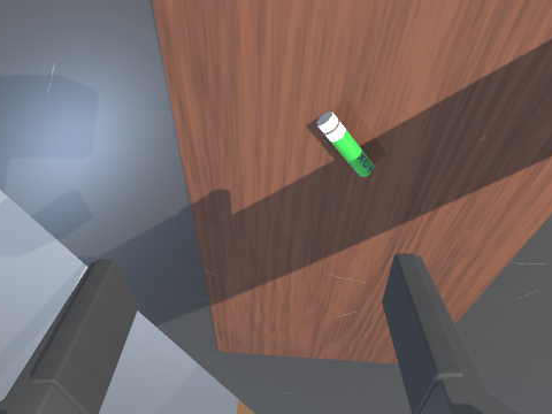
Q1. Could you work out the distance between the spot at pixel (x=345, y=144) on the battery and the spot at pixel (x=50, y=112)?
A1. ~16.7 centimetres

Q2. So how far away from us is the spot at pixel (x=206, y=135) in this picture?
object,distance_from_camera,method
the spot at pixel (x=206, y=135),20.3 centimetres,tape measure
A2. 20.3 centimetres

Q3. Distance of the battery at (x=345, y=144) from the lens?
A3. ~18.9 centimetres

